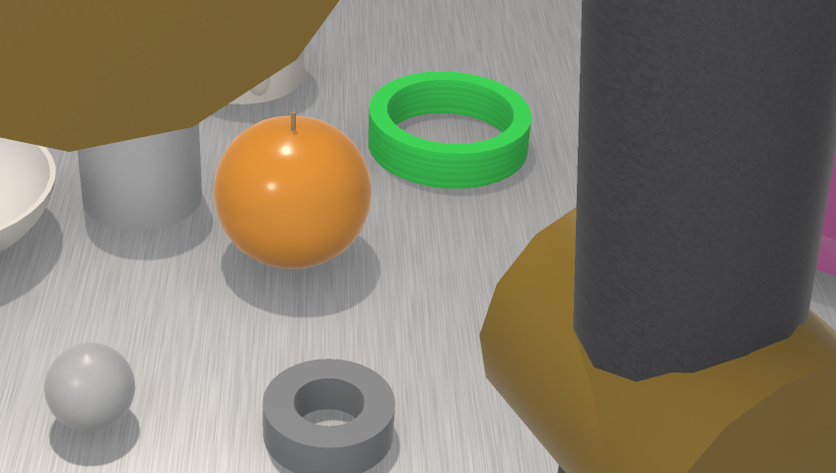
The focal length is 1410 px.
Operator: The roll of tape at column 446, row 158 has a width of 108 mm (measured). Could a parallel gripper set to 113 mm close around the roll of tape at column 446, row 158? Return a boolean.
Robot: True
